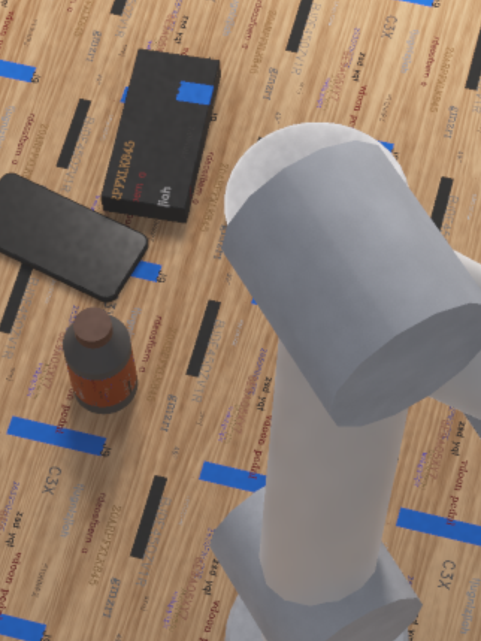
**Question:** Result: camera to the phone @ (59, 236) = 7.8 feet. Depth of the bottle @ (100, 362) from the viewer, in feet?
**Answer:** The depth is 7.2 feet.

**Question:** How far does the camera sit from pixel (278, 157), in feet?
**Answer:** That's 7.9 feet.

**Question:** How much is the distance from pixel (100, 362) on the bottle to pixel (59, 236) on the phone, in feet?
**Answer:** I get 0.7 feet.

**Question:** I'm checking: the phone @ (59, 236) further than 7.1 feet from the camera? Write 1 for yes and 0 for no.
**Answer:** 1

